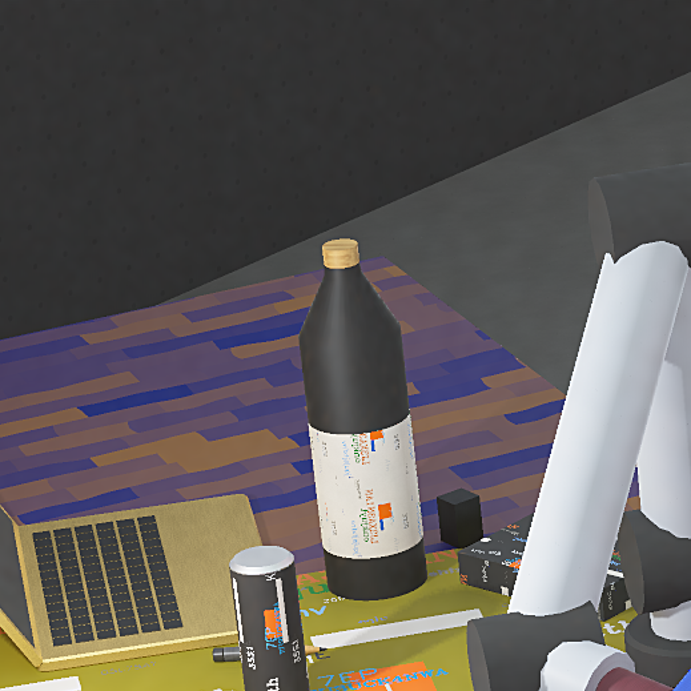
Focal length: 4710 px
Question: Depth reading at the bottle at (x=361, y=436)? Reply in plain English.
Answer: The scene depth at the bottle at (x=361, y=436) is 4.02 meters.

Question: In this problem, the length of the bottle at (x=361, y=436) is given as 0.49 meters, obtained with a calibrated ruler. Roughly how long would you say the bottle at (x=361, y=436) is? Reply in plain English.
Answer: The span of the bottle at (x=361, y=436) along its longest direction is 0.49 meters.

